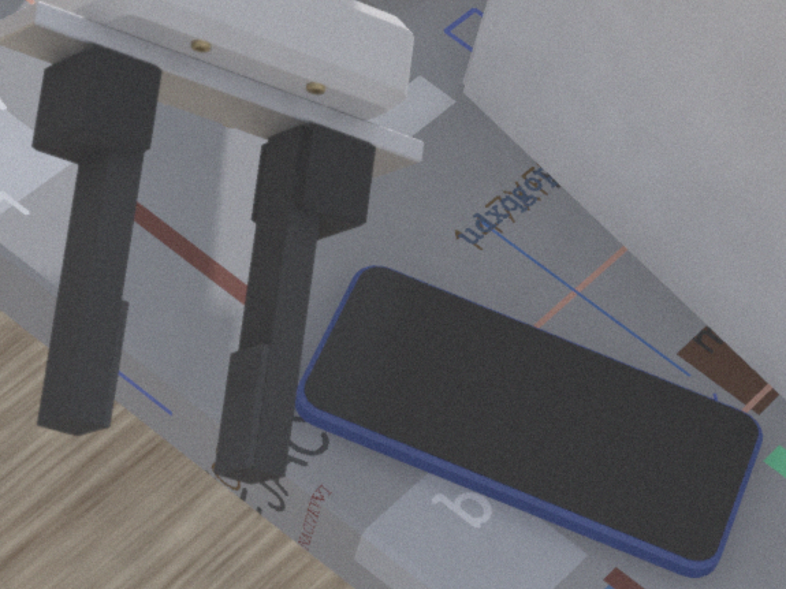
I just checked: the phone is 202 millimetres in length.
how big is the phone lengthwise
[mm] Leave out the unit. 202
